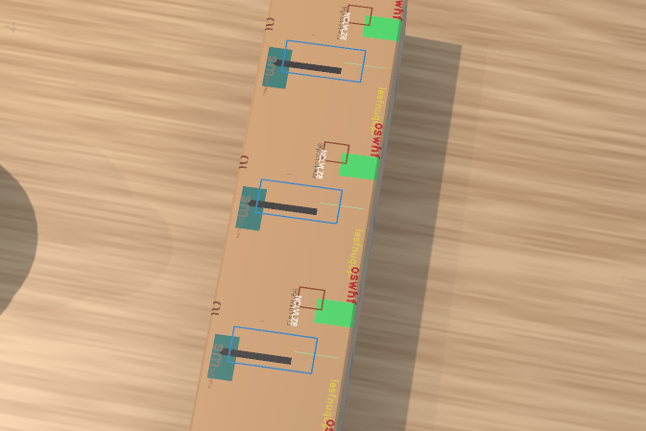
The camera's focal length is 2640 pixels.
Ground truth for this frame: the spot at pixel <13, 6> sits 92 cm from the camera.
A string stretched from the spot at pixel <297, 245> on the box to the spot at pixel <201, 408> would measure 6.3 cm.
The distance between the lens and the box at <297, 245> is 83.3 cm.
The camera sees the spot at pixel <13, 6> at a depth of 92 cm.
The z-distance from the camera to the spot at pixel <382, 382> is 85.3 cm.
